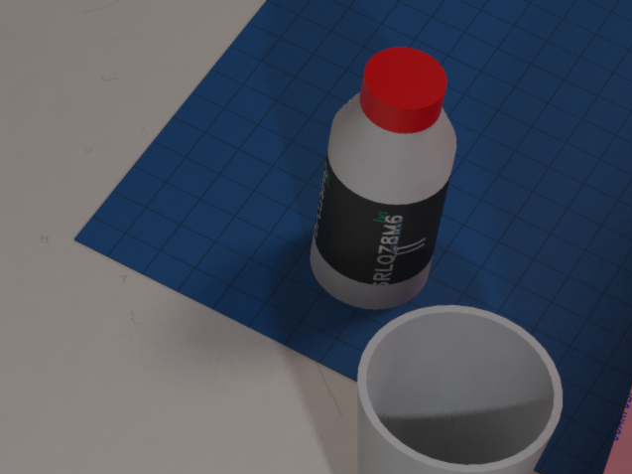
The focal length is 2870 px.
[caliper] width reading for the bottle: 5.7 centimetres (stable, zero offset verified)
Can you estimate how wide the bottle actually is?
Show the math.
Actual size = 5.7 cm (your figure)
There's nothing to calculate: the width is 5.7 cm.
